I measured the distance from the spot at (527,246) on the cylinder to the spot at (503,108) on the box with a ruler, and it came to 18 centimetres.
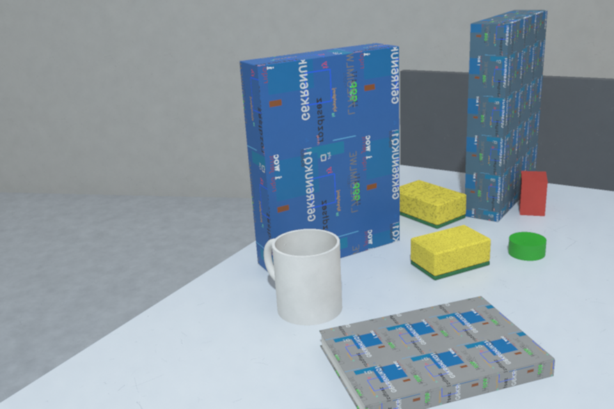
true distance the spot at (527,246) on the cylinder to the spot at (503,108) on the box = 18 centimetres.
